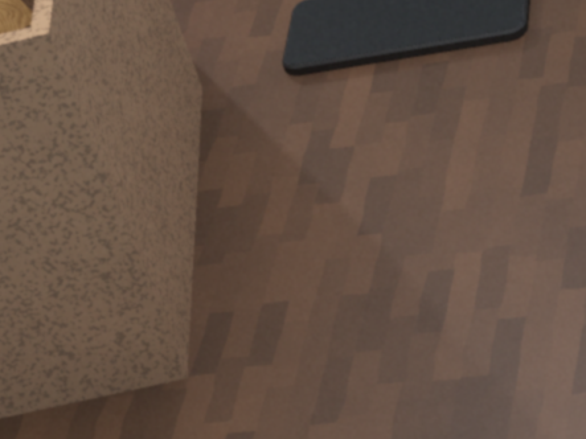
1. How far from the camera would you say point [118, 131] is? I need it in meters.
Estimated at 1.4 meters.
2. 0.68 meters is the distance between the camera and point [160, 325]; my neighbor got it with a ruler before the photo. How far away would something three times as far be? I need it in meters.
Going by the figure you gave, it's 2.04 meters.
